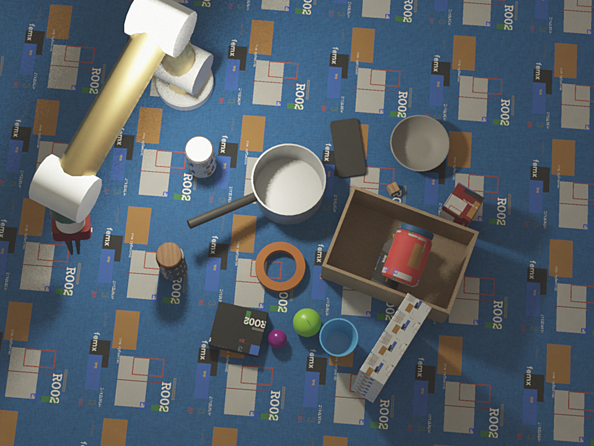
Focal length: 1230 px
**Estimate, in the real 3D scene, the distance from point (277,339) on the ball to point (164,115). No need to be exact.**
Looks like 0.6 m.

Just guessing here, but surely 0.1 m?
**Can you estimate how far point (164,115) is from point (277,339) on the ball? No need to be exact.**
About 0.6 m apart.

